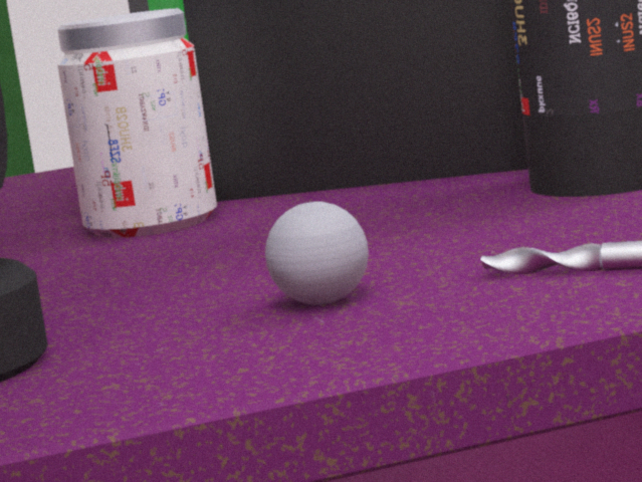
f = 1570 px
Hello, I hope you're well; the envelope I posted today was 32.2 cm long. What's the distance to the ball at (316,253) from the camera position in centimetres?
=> 58.6
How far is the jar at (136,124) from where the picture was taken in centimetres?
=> 79.4
